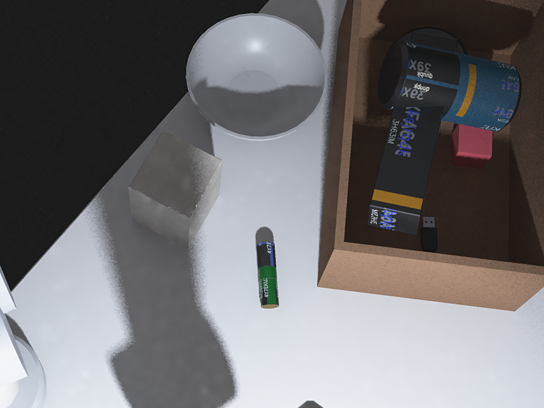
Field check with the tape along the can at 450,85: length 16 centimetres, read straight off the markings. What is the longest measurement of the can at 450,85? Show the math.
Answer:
True size = 16.0 cm (given)
Answer: 16.0 cm
